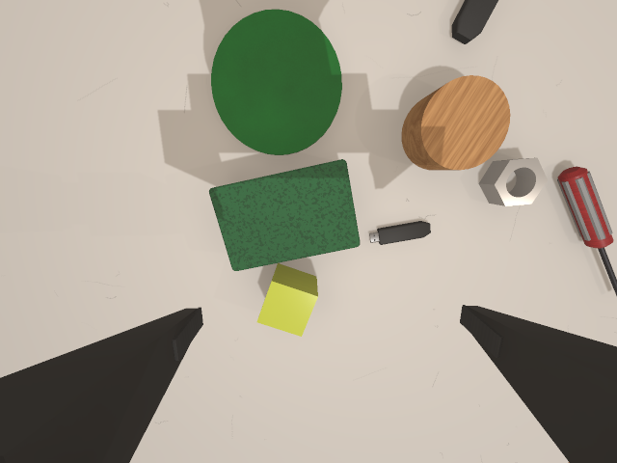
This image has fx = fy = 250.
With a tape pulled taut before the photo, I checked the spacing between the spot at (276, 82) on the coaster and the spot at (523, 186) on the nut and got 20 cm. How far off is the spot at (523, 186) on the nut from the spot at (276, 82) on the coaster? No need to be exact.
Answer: 20 cm
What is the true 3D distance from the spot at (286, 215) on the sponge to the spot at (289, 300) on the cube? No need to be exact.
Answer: 6 cm
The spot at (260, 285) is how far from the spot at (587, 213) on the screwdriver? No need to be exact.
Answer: 26 cm
